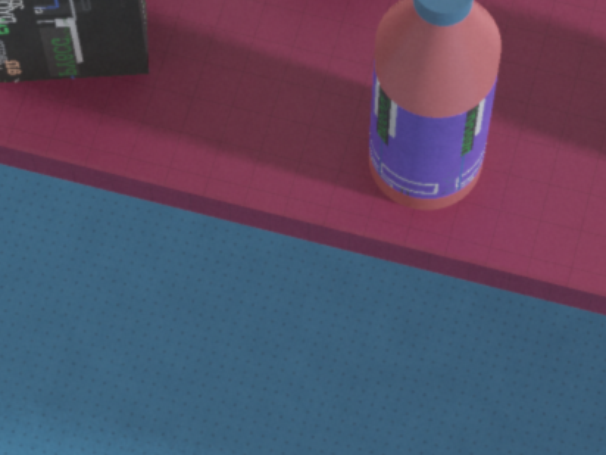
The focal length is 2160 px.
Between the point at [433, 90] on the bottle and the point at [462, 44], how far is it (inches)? about 1.2 inches
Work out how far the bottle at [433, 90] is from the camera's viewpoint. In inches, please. about 43.1 inches
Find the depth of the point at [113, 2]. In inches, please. about 46.4 inches
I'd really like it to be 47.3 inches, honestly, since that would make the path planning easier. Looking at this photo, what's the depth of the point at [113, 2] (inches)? about 46.4 inches
